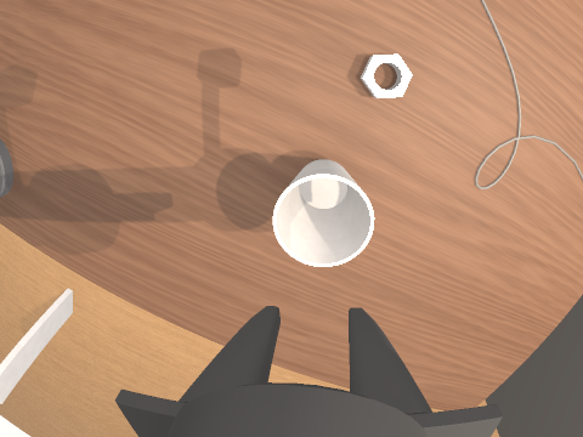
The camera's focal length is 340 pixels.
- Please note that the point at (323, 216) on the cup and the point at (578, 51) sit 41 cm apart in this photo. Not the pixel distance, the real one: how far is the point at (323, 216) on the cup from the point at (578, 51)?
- 41 cm
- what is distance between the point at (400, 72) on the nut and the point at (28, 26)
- ~52.1 cm
